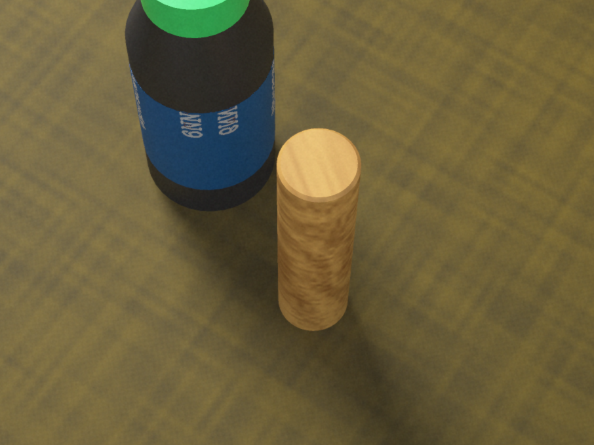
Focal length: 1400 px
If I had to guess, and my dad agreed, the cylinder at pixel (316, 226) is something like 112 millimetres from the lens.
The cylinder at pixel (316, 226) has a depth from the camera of 367 millimetres.
